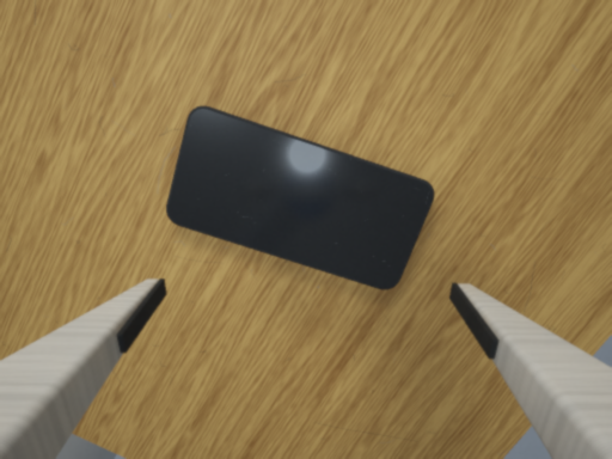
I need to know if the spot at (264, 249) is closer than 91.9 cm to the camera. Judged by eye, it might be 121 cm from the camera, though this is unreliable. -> yep
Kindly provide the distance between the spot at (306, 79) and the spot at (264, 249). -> approx. 10.7 cm
